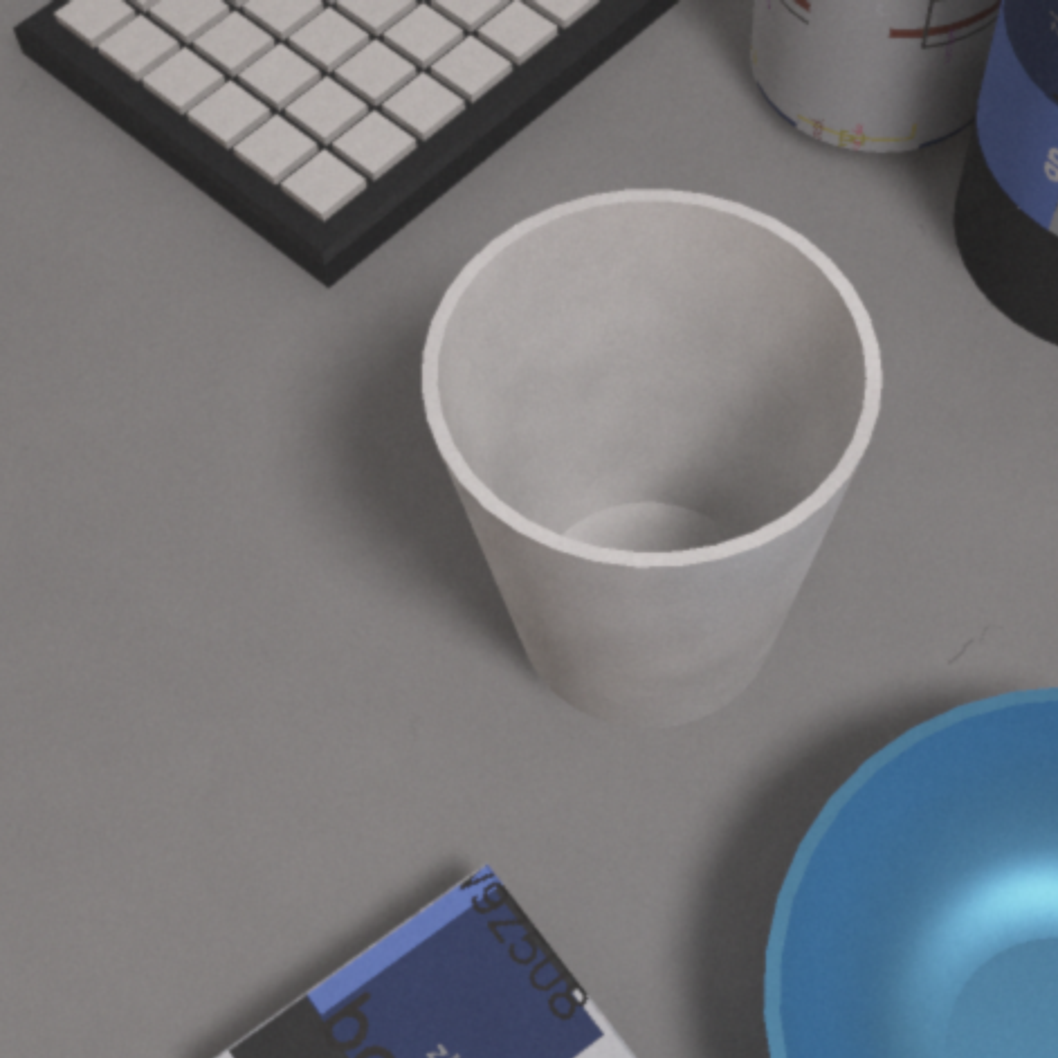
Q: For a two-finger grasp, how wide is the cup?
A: Around 0.086 m
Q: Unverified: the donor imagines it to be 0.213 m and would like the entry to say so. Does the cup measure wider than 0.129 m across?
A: No
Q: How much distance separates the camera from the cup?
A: Around 0.435 m
